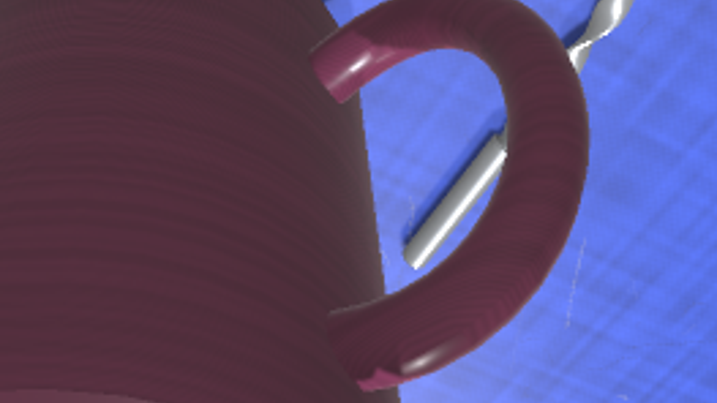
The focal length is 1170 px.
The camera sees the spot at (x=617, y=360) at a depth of 0.27 m.
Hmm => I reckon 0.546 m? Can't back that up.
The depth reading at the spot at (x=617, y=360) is 0.27 m.
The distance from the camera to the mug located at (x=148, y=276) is 0.123 m.
